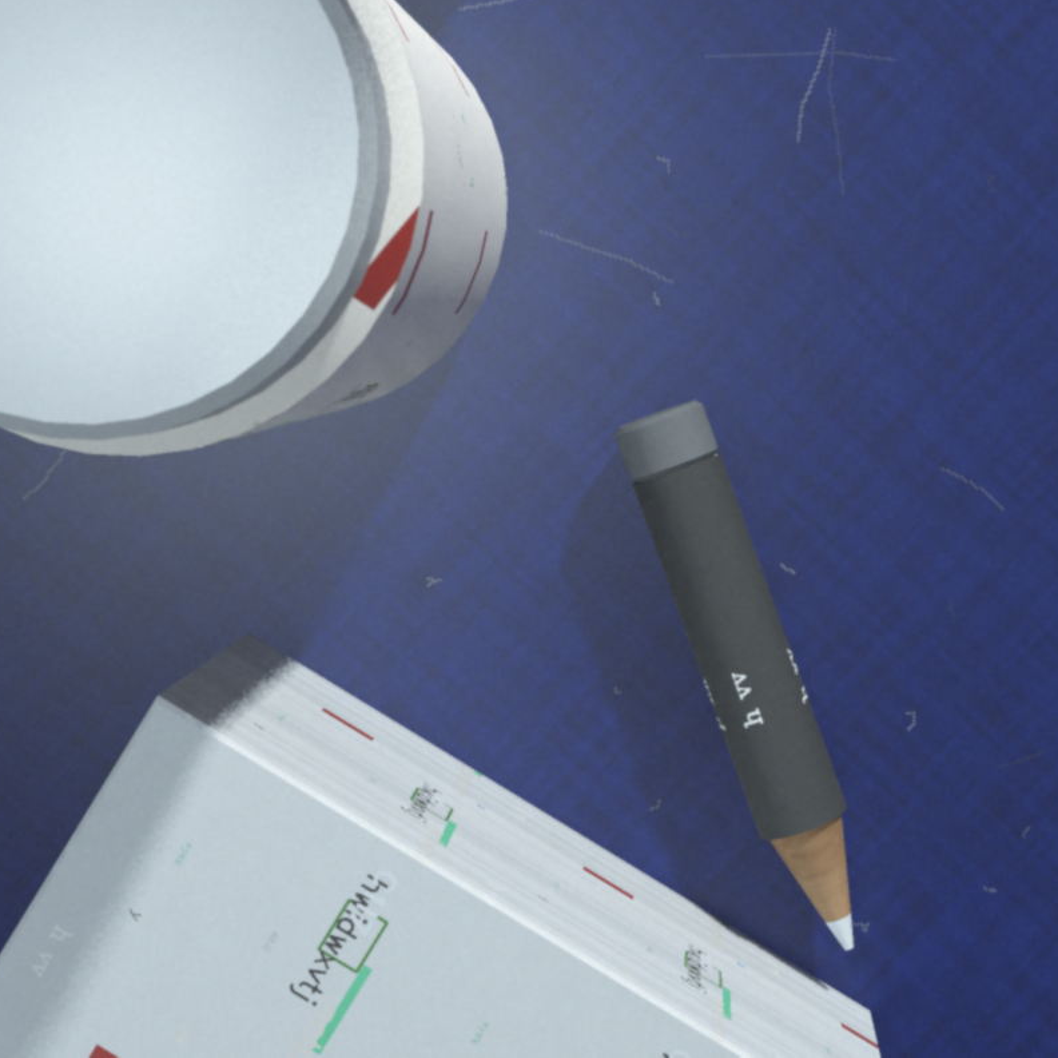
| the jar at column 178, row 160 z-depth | 10.1in |
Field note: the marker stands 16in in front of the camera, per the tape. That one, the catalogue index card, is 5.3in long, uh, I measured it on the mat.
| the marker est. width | 0.7in |
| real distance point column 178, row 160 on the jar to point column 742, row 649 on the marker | 6.7in |
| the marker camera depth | 16in |
